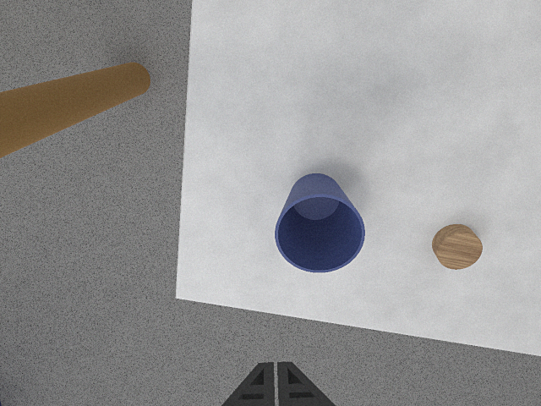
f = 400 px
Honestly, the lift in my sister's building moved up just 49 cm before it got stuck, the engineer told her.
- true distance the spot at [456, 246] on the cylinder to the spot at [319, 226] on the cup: 16 cm
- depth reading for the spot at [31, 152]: 124 cm
